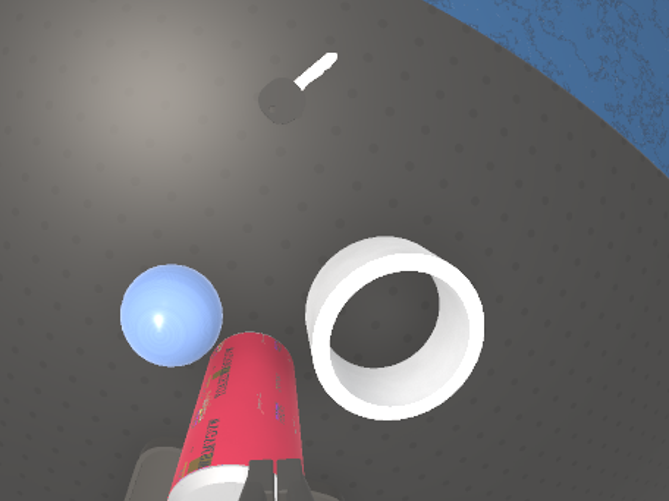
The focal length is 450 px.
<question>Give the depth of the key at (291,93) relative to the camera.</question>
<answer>Roughly 0.237 m from the viewpoint.</answer>
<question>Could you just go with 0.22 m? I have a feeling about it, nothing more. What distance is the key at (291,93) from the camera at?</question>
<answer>It's 0.237 m away.</answer>
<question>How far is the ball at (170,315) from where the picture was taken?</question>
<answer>I'd estimate 0.201 m.</answer>
